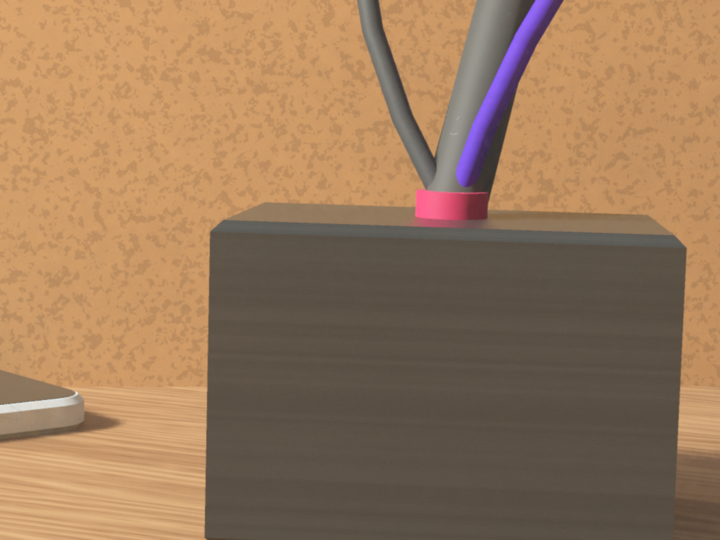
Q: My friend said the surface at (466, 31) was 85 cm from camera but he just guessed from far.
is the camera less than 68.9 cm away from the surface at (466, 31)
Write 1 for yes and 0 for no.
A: 1
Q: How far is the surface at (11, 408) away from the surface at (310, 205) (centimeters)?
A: The straight-line distance between the surface at (11, 408) and the surface at (310, 205) is 9.8 cm.
